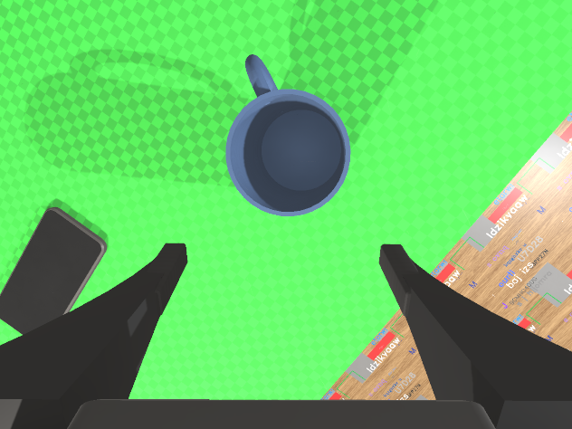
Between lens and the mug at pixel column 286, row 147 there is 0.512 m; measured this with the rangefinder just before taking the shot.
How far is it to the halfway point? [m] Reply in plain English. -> Going by the figure you gave, it's 0.256 m.
